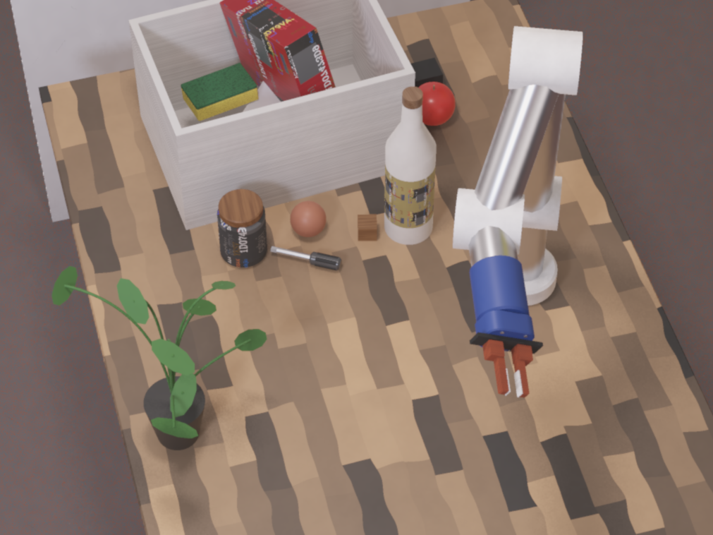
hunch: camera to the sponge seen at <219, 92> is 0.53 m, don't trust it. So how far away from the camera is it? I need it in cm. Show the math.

True size: about 11.2 cm
Endpoints: (187, 103), (252, 79)
Apparent size = sqrt((252 - 187)^2 + (103 - 79)^2) = 69 px
Focal length: about 1980 px
Distance = focal length * true size / apparent size = 1980 * 11.2 / 69 = 321.4 cm
